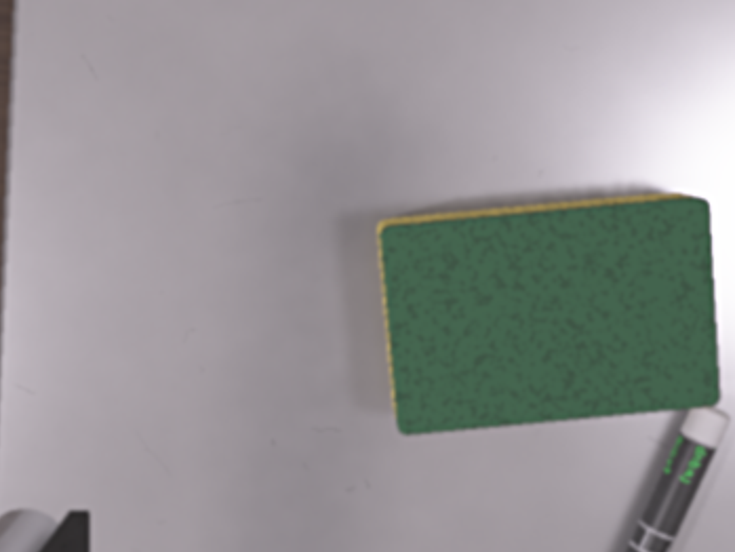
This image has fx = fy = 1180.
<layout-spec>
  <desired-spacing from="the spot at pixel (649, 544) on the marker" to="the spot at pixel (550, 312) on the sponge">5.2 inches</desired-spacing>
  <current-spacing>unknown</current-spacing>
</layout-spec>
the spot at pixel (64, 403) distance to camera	16.8 inches
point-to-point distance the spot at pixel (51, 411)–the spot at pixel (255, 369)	3 inches
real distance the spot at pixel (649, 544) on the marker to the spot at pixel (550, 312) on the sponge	3.8 inches
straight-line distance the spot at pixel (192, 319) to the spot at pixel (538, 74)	5.9 inches
